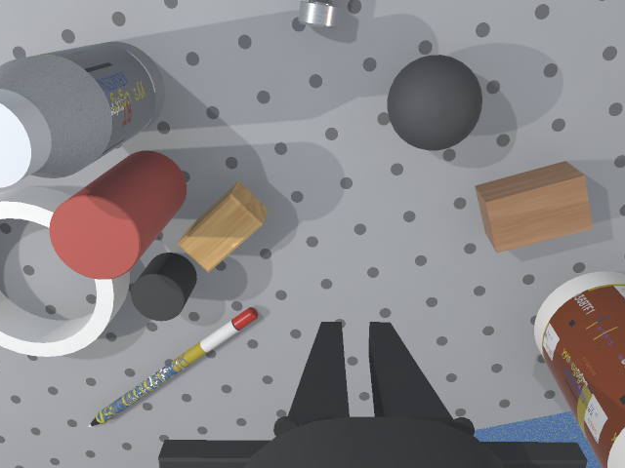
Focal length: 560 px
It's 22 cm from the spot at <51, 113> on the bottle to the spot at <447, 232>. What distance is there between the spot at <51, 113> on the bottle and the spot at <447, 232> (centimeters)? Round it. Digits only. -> 22
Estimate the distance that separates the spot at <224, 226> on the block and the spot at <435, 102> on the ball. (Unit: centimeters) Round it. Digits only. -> 13
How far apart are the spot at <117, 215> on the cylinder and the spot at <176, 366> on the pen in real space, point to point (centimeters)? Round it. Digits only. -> 15
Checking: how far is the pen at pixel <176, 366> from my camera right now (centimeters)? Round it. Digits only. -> 37
